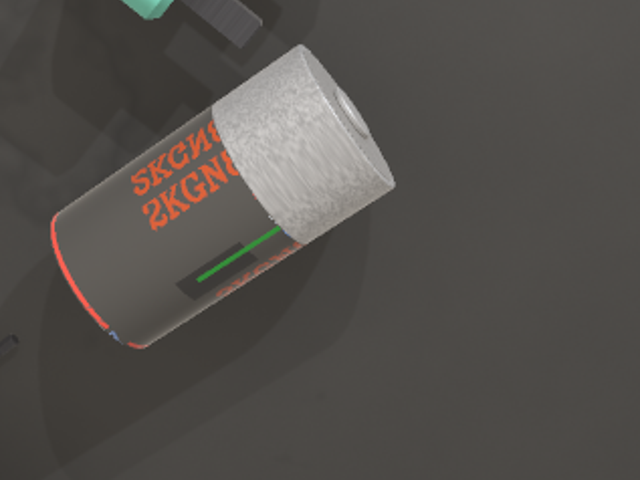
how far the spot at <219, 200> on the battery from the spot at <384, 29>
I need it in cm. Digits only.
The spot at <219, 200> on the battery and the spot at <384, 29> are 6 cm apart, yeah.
6
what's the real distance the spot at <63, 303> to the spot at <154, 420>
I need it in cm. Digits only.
4.1
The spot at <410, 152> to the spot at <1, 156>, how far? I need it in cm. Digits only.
10.1
